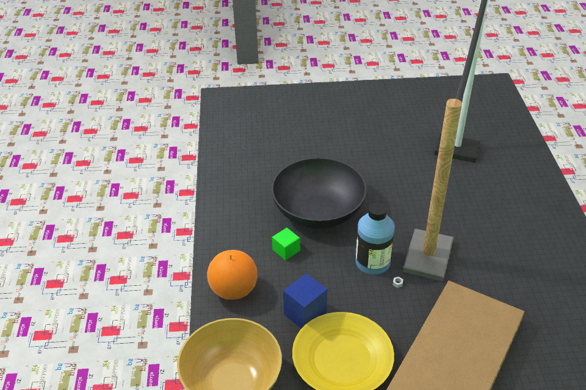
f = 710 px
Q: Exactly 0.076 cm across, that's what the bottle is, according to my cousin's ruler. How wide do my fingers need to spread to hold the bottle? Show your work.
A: 0.076 cm can't be right, so I'll go by the picture.
Depth ≈ 118.3 cm
Opposite edges: (357, 236), (392, 240)
Size in pixels = sqrt((392 - 357)^2 + (240 - 236)^2) = 35 px
True size = depth * size in pixels / focal length = 118.3 * 35 / 710 = 5.8 cm
